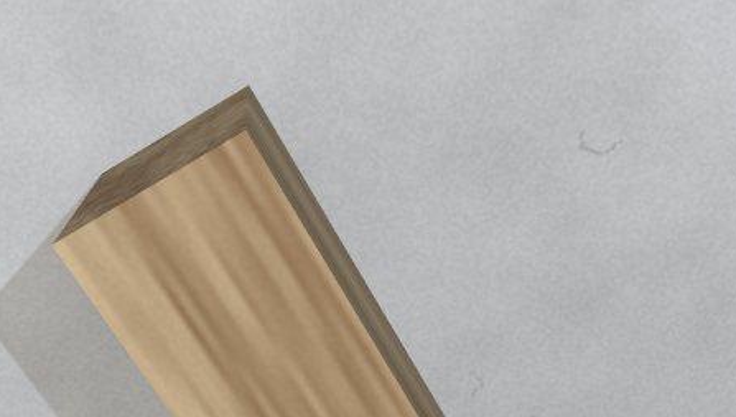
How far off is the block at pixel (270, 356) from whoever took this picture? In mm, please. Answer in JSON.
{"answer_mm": 100}
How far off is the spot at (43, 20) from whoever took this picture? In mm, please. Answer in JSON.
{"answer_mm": 117}
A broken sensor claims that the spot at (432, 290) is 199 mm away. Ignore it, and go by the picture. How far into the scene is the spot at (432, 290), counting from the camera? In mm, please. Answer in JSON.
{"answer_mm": 136}
